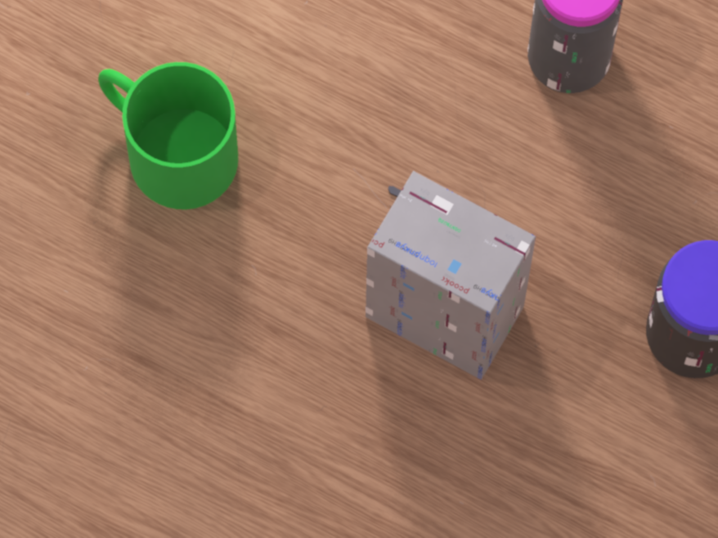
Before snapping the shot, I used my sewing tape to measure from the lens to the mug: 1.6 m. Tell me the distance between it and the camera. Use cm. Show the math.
Distance from the camera: about 160.0 cm (as stated)
No estimate is needed, so the answer is 160.0 cm.
